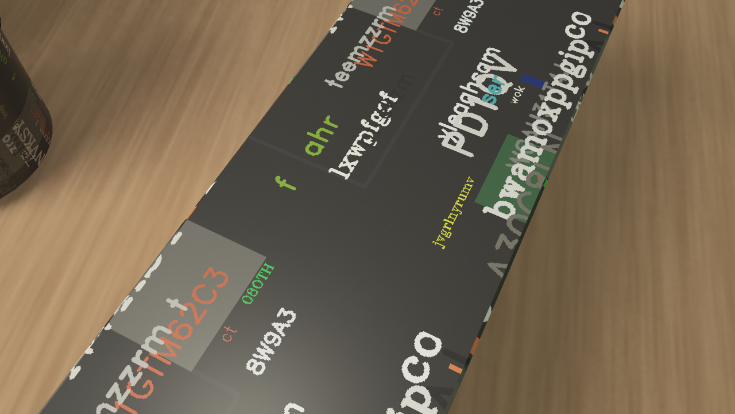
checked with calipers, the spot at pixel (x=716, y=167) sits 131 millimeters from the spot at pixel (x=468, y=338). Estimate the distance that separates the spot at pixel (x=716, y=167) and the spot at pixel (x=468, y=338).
131 millimeters.
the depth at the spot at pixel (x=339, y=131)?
About 134 millimeters.
